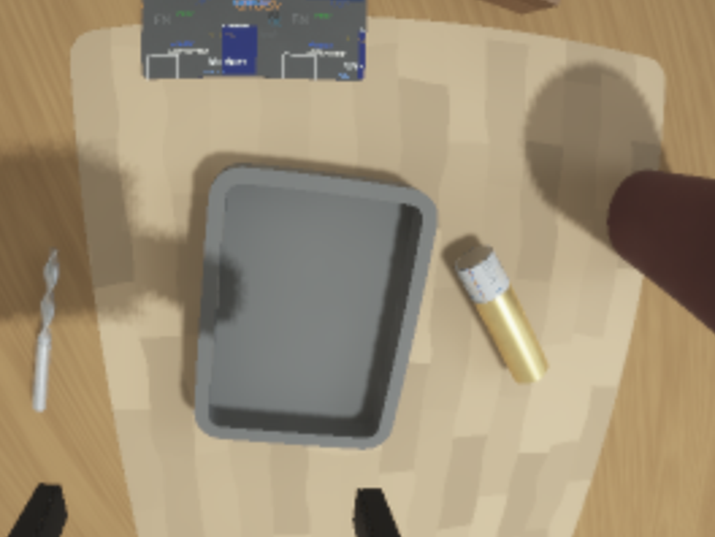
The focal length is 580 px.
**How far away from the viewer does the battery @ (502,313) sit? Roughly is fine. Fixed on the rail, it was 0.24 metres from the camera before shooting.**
0.24 metres

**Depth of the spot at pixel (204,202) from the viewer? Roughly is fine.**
0.22 metres

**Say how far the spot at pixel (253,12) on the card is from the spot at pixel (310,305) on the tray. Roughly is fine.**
0.12 metres

